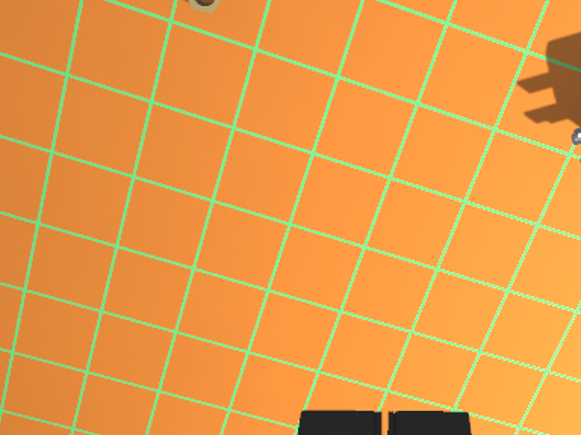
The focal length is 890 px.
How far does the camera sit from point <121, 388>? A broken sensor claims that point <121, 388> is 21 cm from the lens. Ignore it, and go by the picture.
43.2 cm
